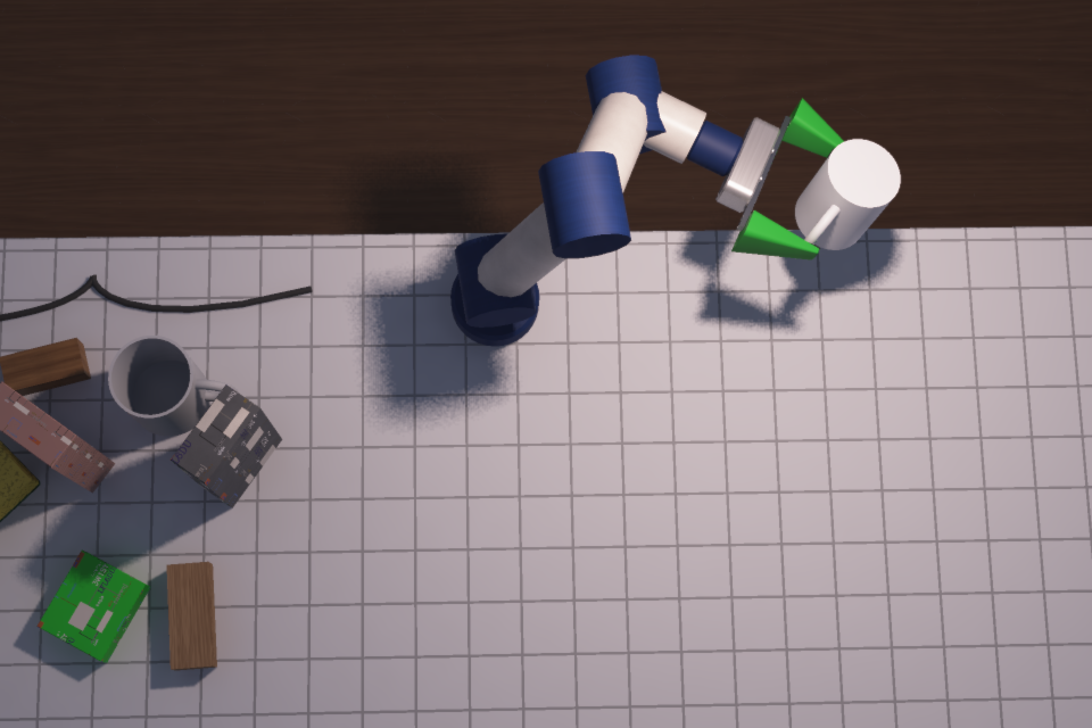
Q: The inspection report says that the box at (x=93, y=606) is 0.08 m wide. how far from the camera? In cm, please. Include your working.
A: Actual size = 8.0 cm, as given
Edges: (60, 587), (127, 626)
Size in pixels = sqrt((127 - 60)^2 + (626 - 587)^2) = 78 px
Focal length: about 1740 px
Depth = focal length * actual size / size in pixels = 1740 * 8.0 / 78 = 178.5 cm
